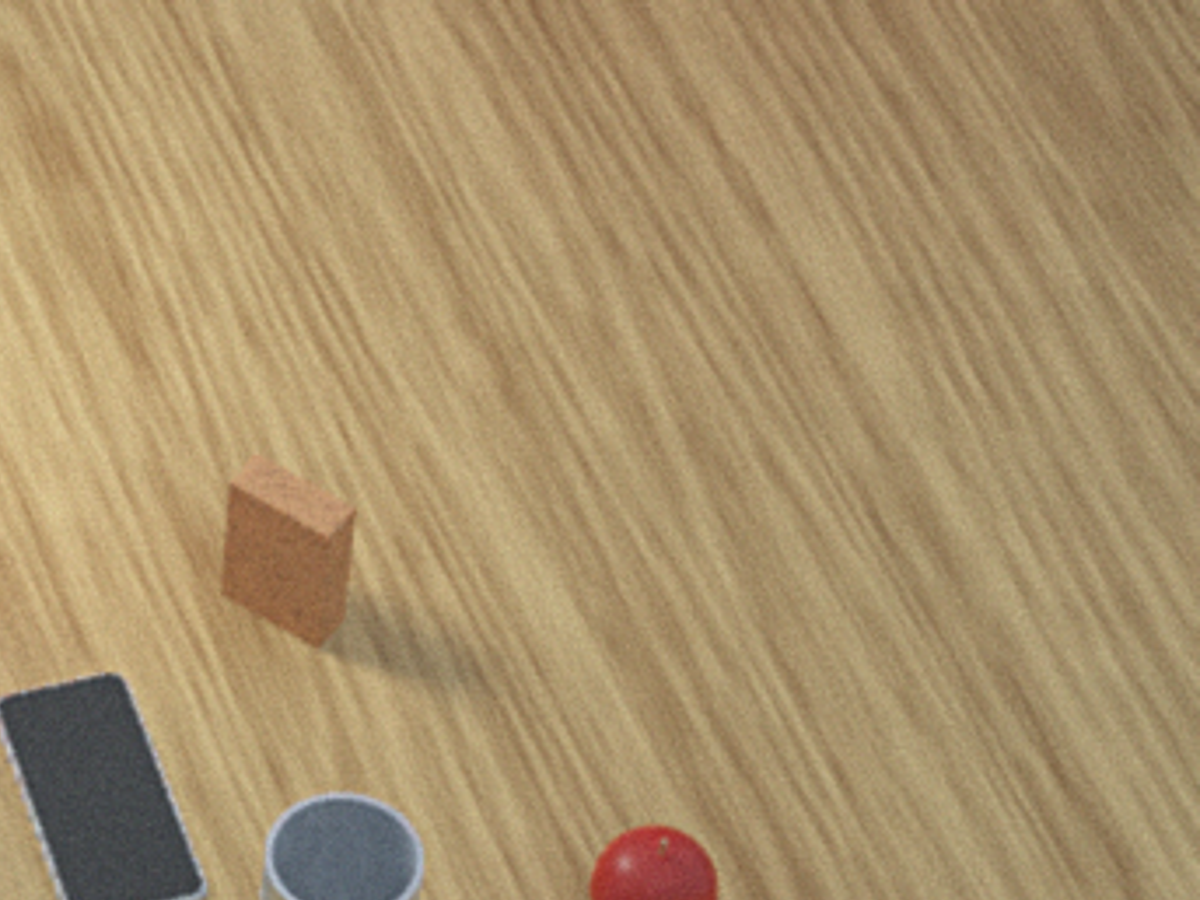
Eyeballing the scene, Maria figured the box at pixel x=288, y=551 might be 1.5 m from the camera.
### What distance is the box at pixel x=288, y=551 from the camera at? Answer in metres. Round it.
2.3 m

